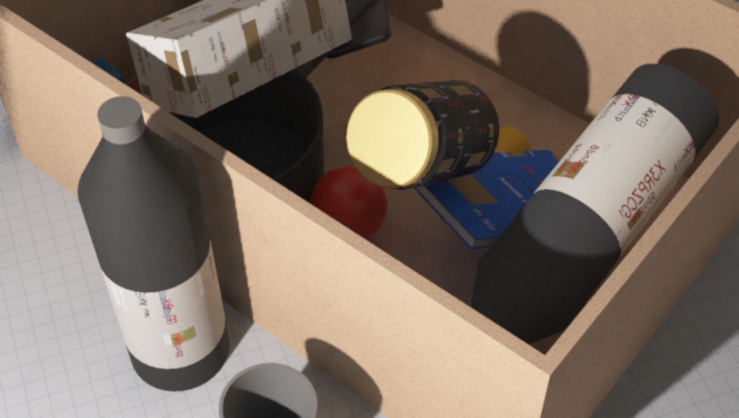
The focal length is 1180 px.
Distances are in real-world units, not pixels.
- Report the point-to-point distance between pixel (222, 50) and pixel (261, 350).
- ~26.6 centimetres
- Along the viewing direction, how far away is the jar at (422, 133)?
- ~92.1 centimetres
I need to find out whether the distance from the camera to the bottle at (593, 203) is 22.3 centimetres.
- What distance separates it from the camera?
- ~94.1 centimetres
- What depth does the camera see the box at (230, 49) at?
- ~102 centimetres
